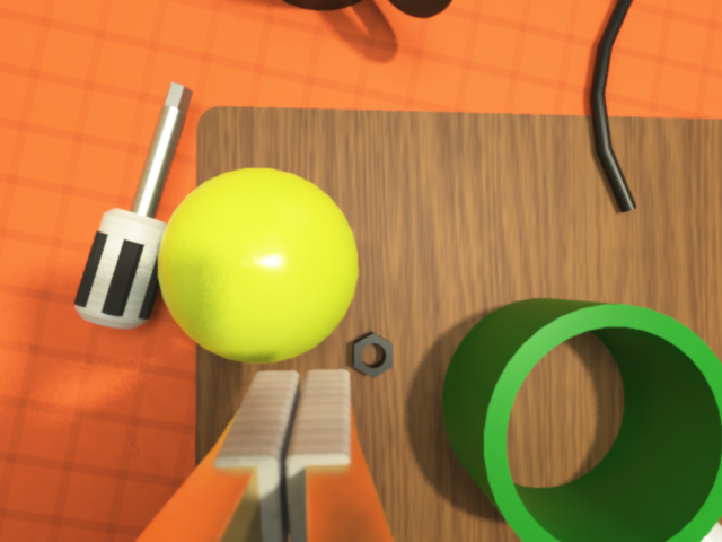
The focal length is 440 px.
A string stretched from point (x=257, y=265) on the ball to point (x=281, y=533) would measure 7 cm.
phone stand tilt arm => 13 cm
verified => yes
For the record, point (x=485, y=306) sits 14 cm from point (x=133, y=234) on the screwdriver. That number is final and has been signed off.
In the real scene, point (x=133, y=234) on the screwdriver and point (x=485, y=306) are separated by 14 cm, point to point.
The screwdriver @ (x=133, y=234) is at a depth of 15 cm.
